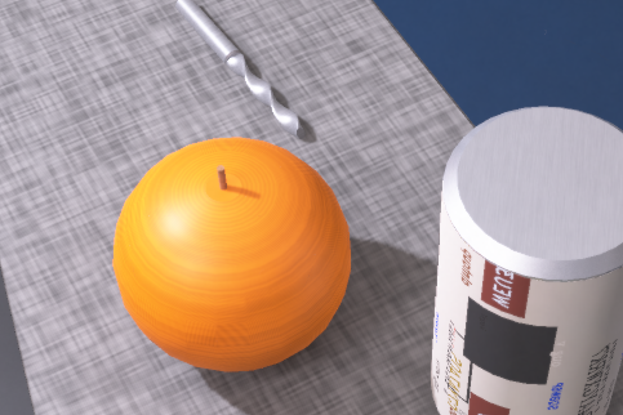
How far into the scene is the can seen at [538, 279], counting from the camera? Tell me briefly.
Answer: Roughly 388 millimetres.
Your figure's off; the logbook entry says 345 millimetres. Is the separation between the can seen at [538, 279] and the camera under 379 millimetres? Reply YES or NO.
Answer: YES
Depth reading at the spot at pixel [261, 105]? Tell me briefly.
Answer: 524 millimetres from the camera.
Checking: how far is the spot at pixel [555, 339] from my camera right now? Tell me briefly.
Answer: It's 366 millimetres away.
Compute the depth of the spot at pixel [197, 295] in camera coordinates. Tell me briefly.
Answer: That's 405 millimetres.
